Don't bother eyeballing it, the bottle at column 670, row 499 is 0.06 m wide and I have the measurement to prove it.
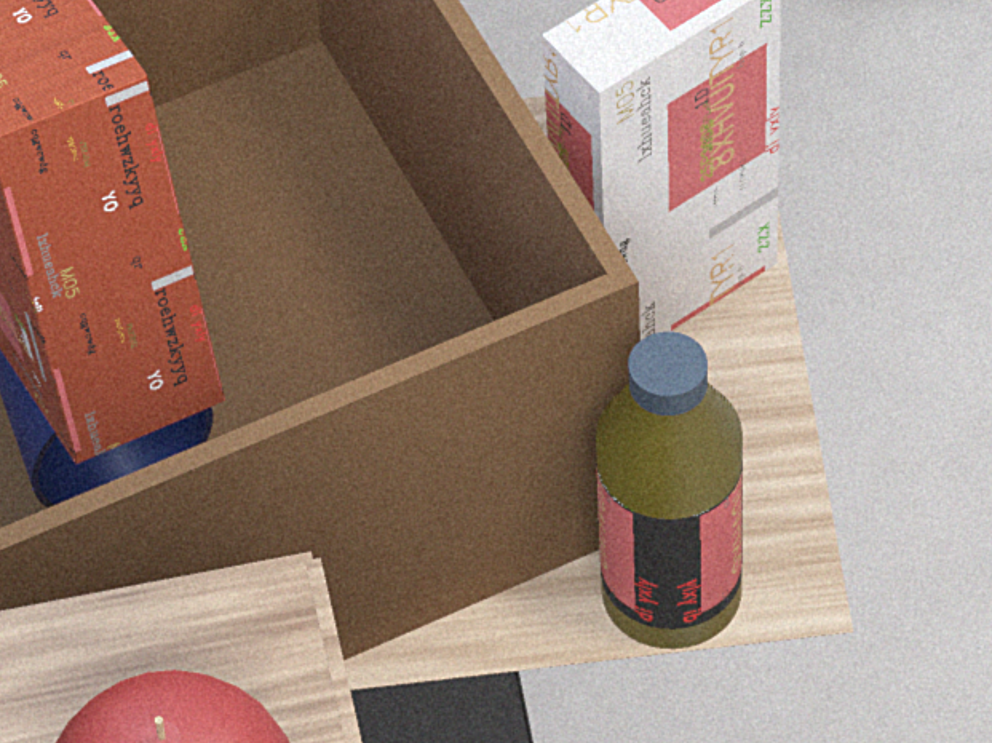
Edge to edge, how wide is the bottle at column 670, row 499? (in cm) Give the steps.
Actual span ≈ 6.0 cm (your figure)
There's nothing to calculate: the width is 6.0 cm.
